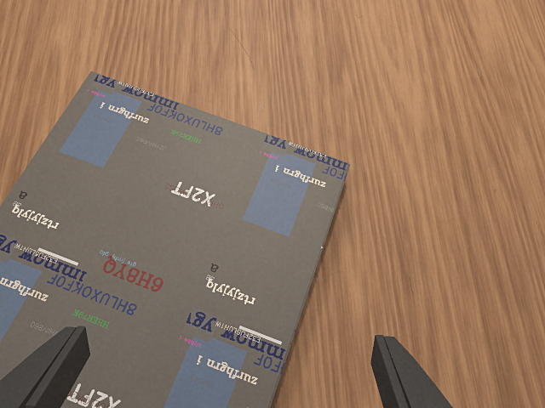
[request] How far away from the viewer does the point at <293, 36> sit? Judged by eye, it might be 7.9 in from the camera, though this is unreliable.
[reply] Maybe 10.9 in.
